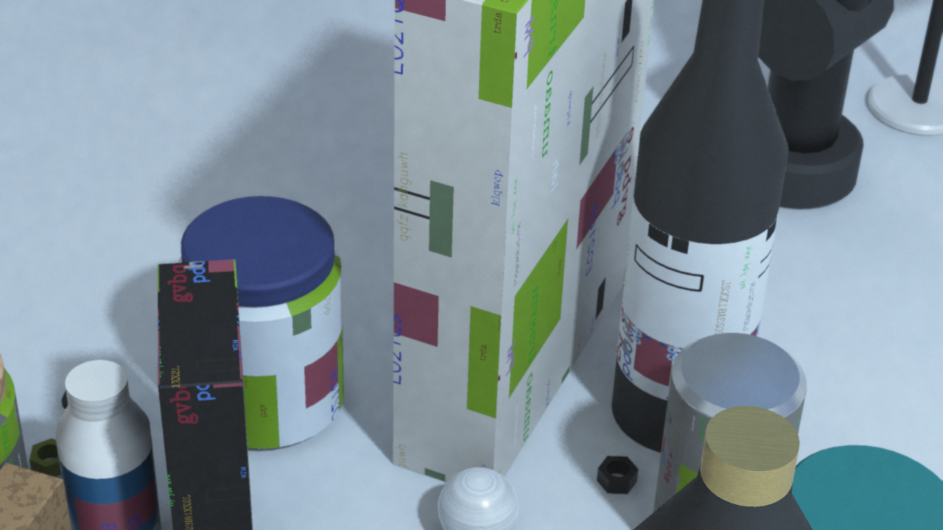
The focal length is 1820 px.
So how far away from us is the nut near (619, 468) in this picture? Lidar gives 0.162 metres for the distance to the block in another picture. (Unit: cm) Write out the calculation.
Actual size ≈ 2.2 cm
Opposite edges: (597, 474), (637, 474)
Size in the image = 637 - 597 = 40 px
Distance from the camera = focal length * actual size / size in the image = 1820 * 2.2 / 40 = 100.1 cm
